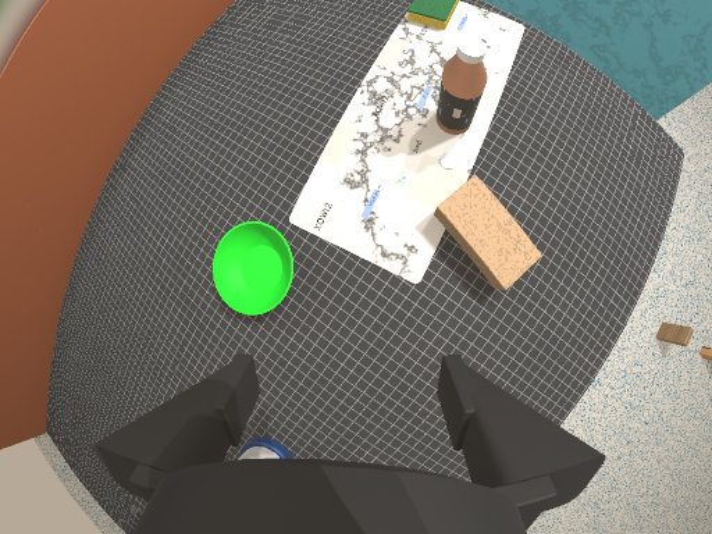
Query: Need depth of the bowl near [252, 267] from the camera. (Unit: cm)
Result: about 44.2 centimeters
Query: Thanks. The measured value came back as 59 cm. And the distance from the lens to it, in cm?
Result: 59 centimeters
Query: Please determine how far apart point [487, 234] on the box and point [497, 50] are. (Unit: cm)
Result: about 45.2 centimeters
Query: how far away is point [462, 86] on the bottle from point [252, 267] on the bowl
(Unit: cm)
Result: about 49.5 centimeters
